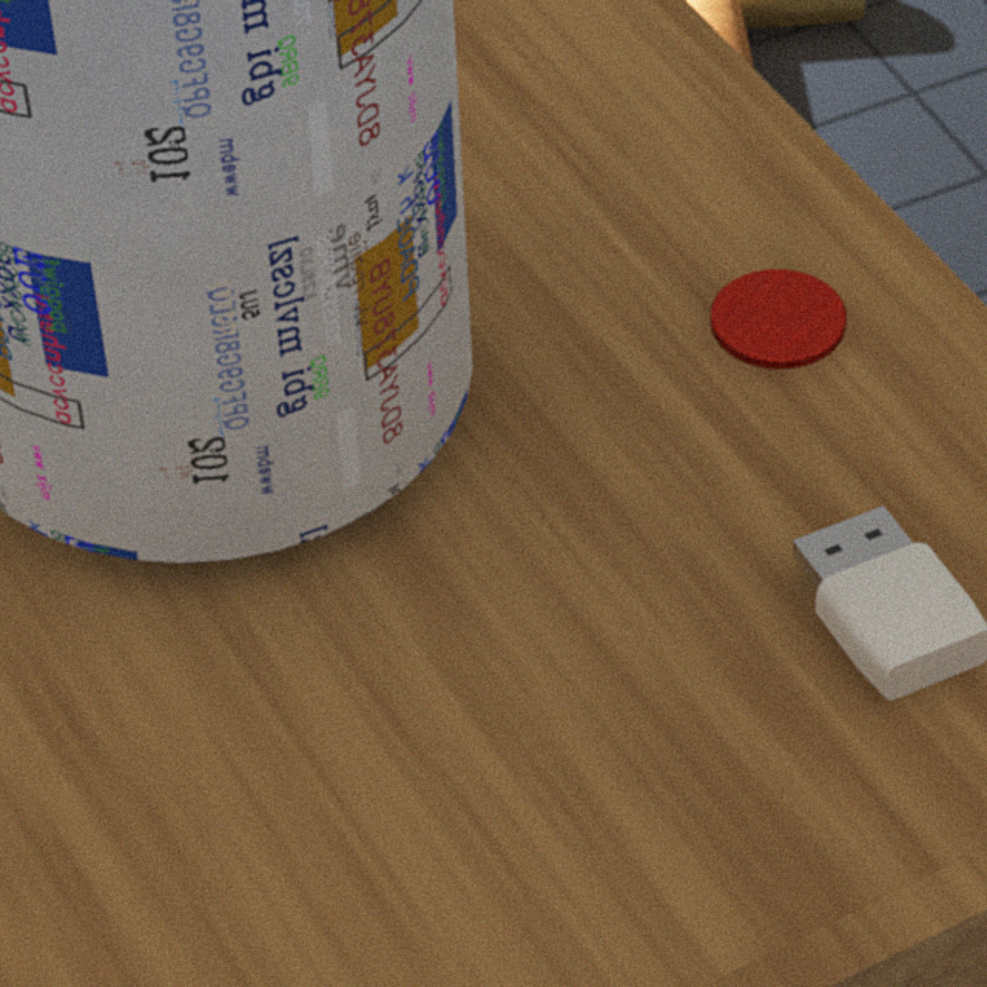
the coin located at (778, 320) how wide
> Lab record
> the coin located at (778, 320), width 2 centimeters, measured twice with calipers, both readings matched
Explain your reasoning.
Real size = 2.0 cm (given)
No estimate is needed, so the answer is 2.0 cm.
